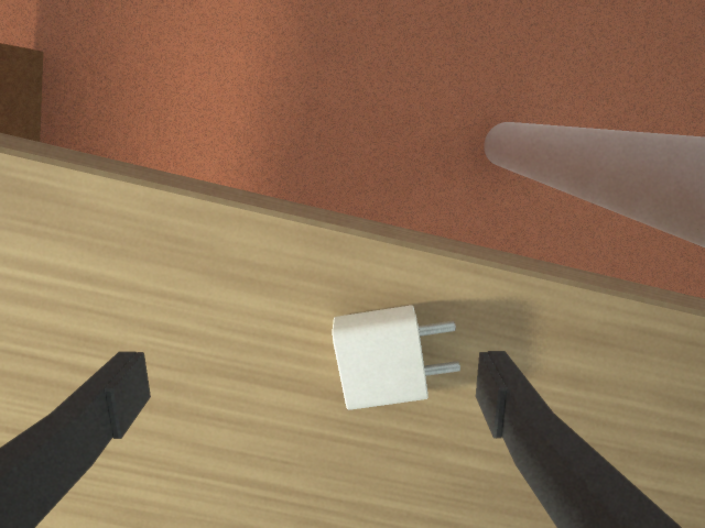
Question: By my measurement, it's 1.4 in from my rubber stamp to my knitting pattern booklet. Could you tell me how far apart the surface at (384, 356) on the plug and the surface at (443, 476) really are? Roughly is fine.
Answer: Around 3 in, point to point.

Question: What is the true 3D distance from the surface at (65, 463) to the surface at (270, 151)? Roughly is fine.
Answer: Looks like 38 in.

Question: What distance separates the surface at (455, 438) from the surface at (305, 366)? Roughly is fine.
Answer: I get 3 in.

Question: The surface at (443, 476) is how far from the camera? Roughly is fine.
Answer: Roughly 9 in from the viewpoint.

